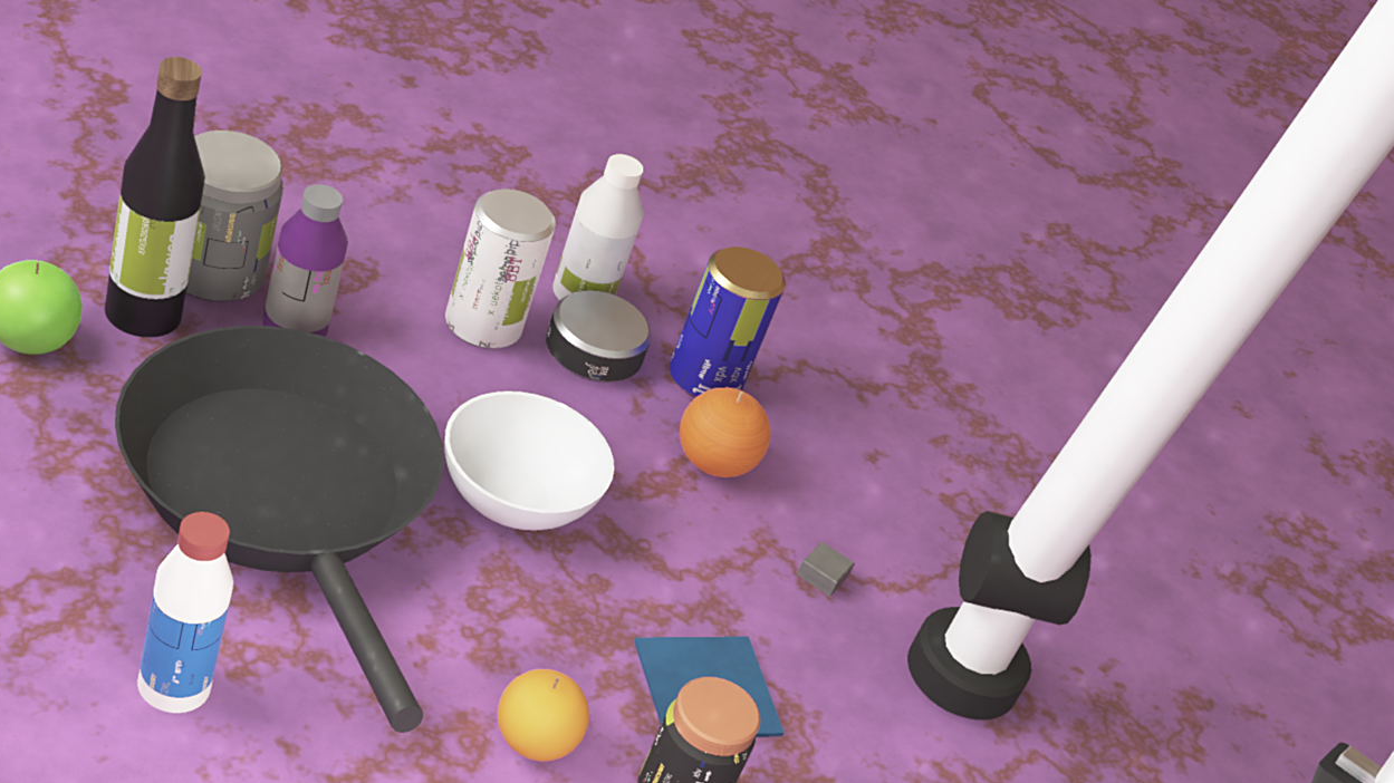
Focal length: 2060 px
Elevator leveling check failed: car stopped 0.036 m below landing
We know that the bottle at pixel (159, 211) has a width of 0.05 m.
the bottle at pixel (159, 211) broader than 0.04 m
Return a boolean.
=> True
